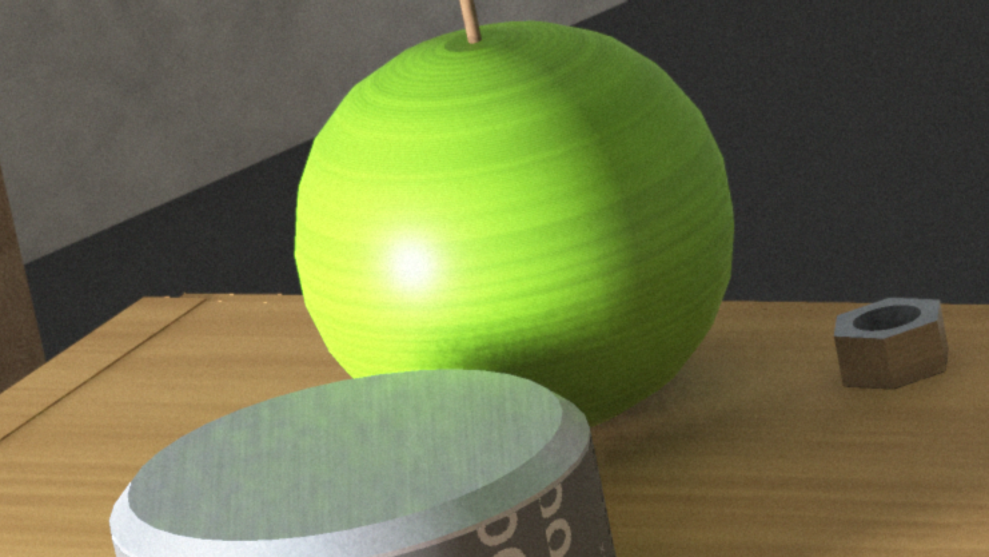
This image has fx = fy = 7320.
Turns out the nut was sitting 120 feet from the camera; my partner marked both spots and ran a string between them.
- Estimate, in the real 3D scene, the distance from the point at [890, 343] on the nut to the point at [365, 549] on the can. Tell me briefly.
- Looks like 0.5 feet.
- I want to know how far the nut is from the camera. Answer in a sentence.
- Roughly 4.4 feet. The 120 feet figure must have the wrong number or unit.
